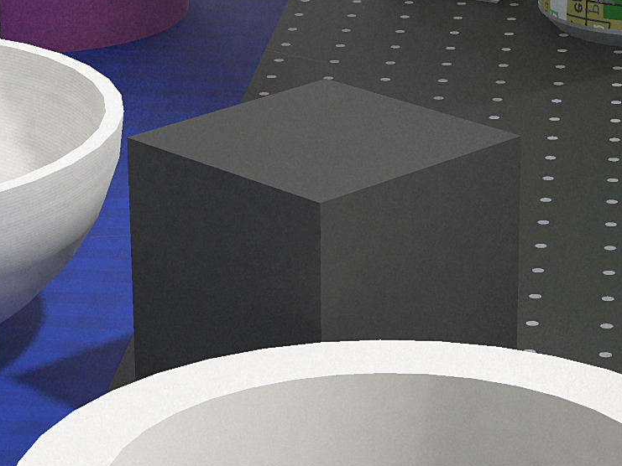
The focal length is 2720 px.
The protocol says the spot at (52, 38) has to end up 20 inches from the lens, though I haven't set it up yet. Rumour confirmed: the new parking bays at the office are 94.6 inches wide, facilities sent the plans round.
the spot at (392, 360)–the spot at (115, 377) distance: 2.8 inches
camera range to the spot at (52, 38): 24.8 inches
